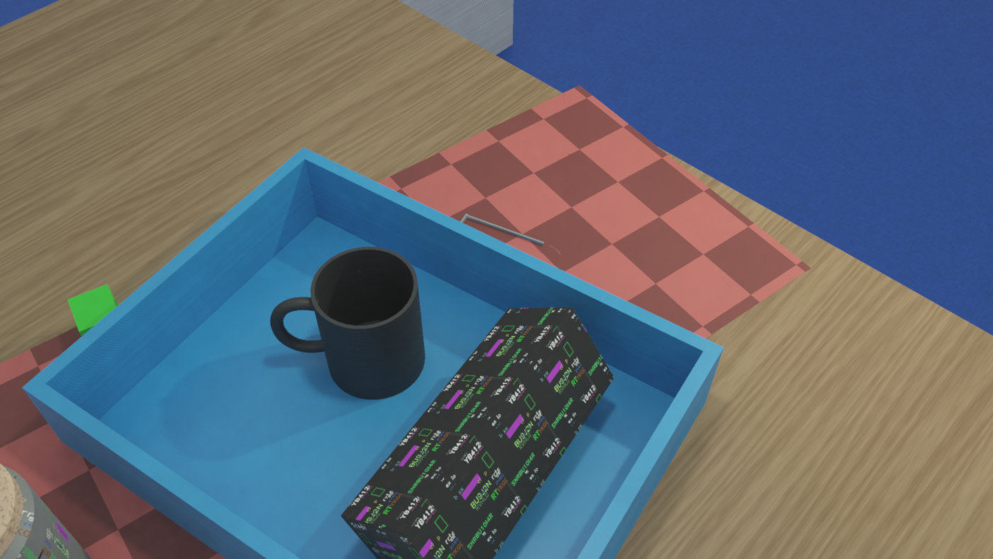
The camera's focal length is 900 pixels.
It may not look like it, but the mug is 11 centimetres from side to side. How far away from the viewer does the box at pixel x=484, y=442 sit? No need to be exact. 56 centimetres
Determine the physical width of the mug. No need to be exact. 11 centimetres
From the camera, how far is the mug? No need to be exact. 70 centimetres
